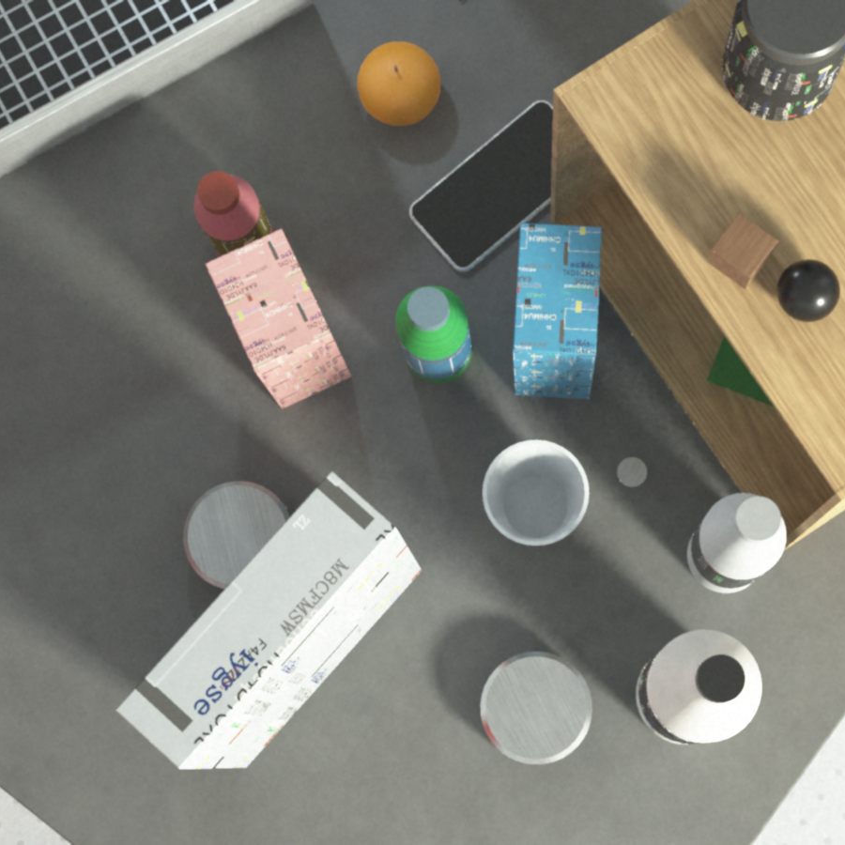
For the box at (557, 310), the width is 0.06m.
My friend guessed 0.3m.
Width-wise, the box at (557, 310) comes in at 0.06m.
